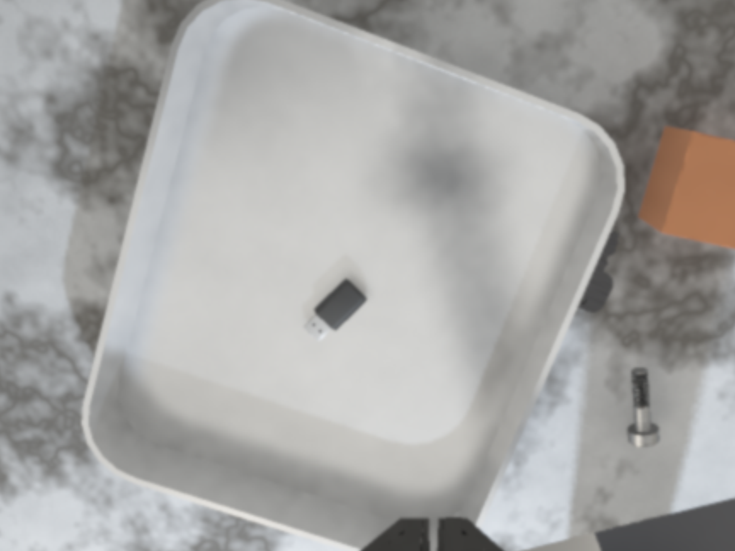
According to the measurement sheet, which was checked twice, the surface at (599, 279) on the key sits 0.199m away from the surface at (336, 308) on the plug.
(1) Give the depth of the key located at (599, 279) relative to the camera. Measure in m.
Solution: It's 0.567m away.
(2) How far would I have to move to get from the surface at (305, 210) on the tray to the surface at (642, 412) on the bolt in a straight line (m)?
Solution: 0.299m
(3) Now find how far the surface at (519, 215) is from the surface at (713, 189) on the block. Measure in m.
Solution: It comes to 0.137m.
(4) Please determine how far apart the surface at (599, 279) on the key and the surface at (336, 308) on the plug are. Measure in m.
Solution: It's 0.199m, as stated.
